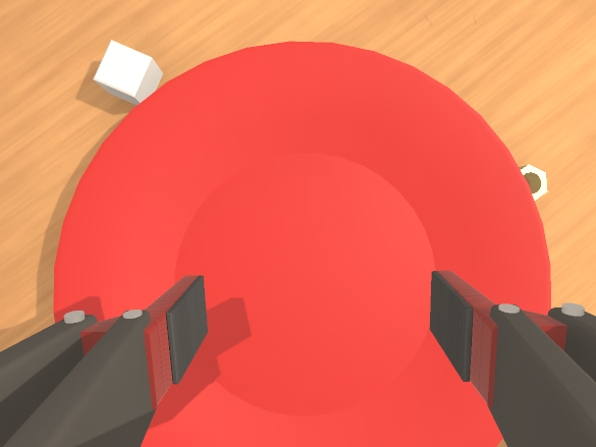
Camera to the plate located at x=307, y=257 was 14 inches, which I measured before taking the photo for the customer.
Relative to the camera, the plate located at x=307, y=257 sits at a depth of 14 inches.
